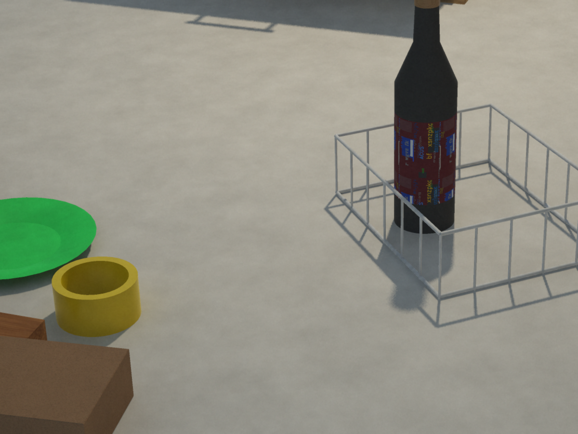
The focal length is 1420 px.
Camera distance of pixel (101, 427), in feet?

4.5 ft

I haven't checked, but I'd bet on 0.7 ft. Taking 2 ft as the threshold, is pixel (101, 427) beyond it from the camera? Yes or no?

yes

